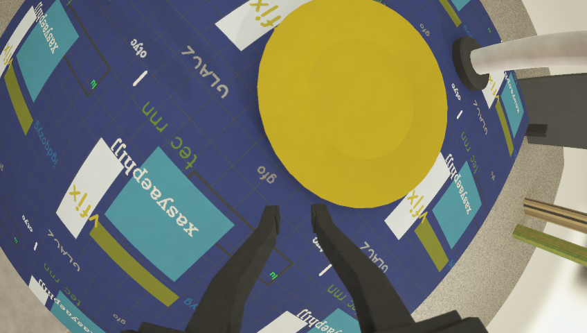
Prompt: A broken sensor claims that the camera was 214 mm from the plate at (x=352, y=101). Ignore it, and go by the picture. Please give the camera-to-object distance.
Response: 227 mm

